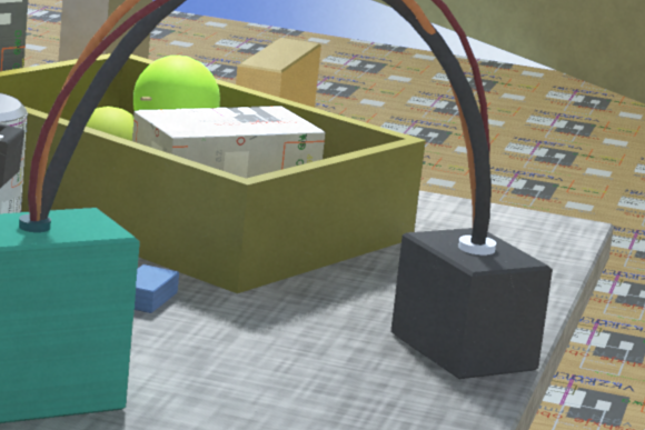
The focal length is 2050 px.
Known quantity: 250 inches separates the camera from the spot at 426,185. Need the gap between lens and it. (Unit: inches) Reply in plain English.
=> Seen from the camera, the spot at 426,185 lies at a depth of 250 inches.
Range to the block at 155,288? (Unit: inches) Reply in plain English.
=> The z-distance from the camera to the block at 155,288 is 69 inches.
